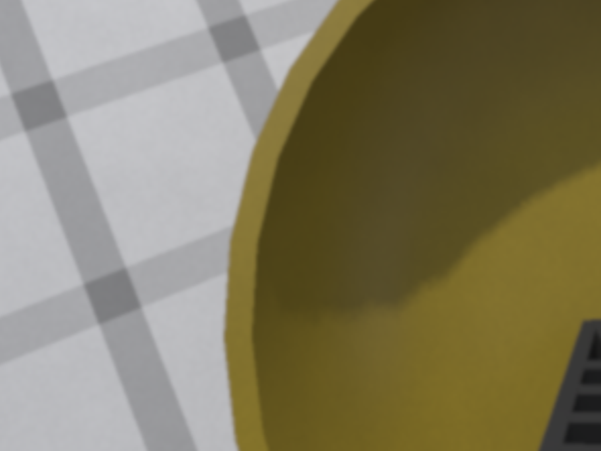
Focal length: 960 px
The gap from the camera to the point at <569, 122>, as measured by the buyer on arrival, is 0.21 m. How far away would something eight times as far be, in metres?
Going by the figure you gave, it's 1.68 m.

